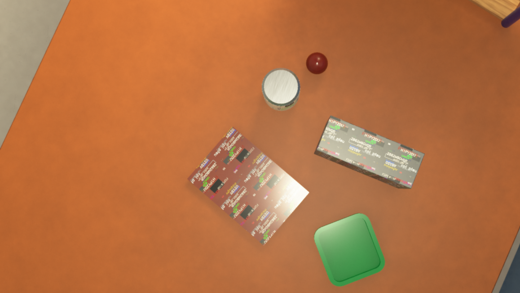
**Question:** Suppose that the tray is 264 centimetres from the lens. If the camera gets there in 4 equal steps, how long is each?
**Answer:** 66 centimetres.

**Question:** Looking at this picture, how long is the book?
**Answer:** 25 centimetres.

